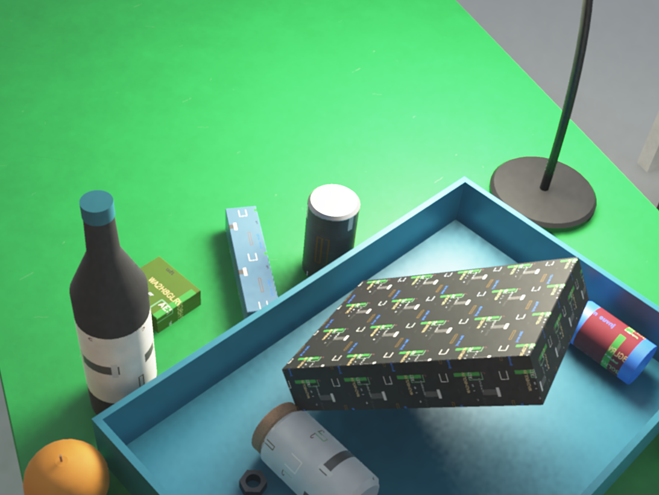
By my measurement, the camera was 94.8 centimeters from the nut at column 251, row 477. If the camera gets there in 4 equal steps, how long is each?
23.7 centimeters

